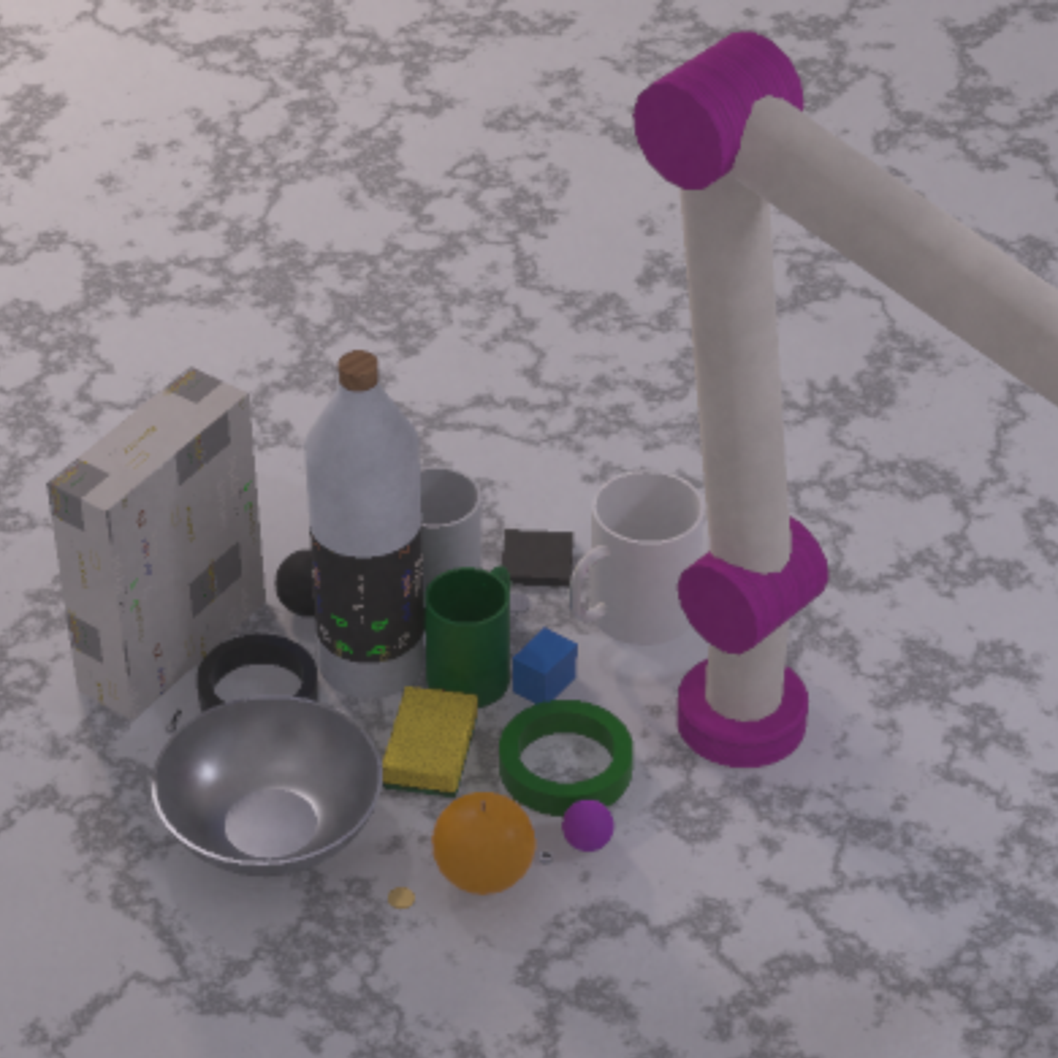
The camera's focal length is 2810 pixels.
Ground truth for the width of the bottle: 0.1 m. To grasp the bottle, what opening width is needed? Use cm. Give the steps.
Real size = 10.0 cm (given)
There's nothing to calculate: the width is 10.0 cm.
